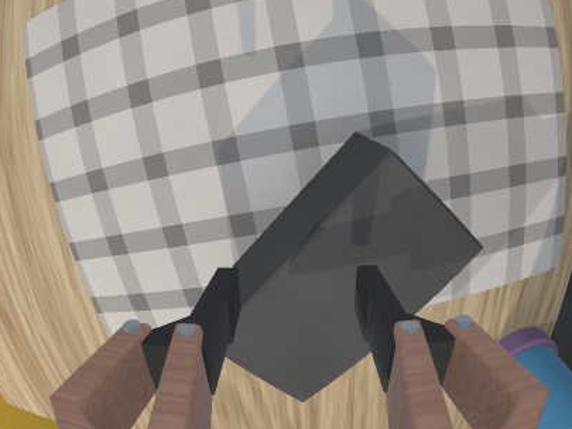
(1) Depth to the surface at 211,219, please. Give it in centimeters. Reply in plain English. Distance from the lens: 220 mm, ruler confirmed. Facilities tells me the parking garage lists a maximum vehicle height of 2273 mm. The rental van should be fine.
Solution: The camera is separated from the surface at 211,219 by 22 centimetres.
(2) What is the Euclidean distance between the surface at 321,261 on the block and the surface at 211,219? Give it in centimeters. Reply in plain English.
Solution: Straight-line distance, the surface at 321,261 on the block to the surface at 211,219: 10.9 centimetres.
